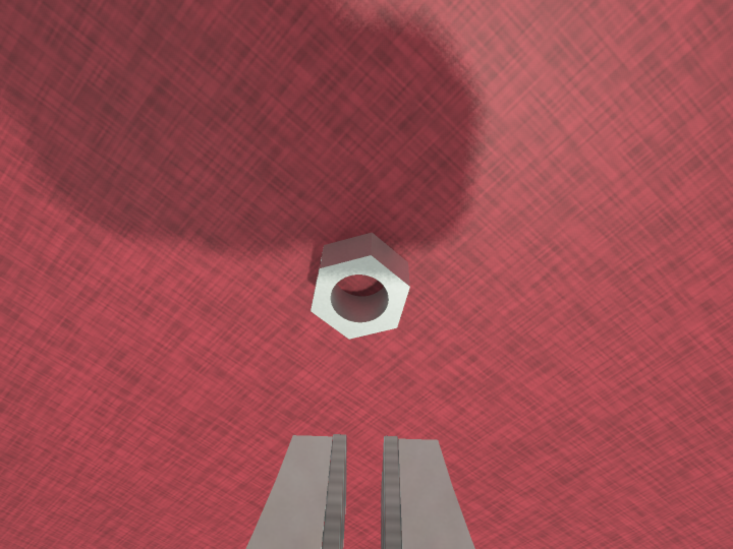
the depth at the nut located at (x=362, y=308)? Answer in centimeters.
17.4 cm
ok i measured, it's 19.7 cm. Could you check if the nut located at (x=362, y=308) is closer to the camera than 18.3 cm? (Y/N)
N
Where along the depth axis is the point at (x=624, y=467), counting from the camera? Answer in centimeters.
24.7 cm
